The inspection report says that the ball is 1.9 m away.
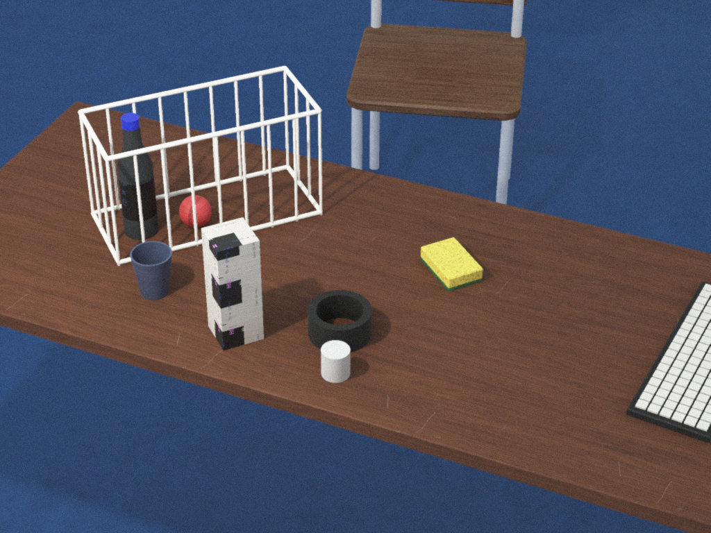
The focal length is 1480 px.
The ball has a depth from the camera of 1.9 m.
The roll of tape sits 1.77 m from the camera.
